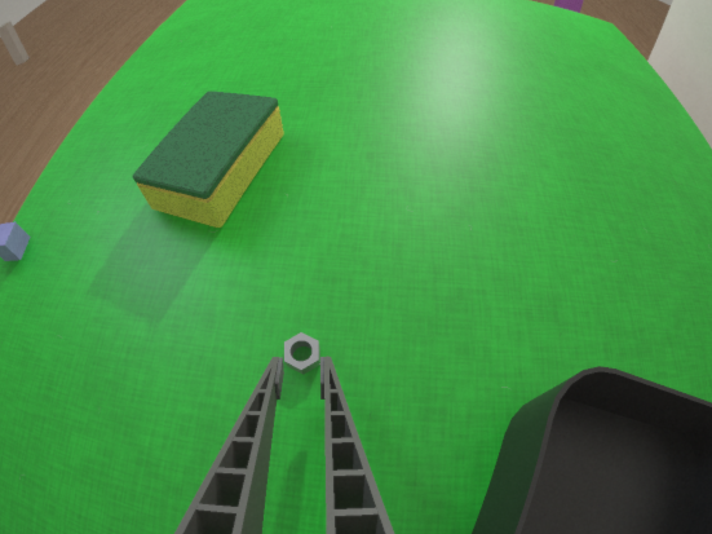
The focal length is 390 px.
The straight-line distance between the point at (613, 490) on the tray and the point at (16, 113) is 266.9 cm.
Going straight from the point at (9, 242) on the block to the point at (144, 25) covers 254.6 cm.
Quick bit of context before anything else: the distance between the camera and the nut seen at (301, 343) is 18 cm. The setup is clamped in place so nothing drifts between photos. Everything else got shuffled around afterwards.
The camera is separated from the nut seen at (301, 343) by 18 cm.
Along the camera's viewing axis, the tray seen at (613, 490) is 13.9 cm out.
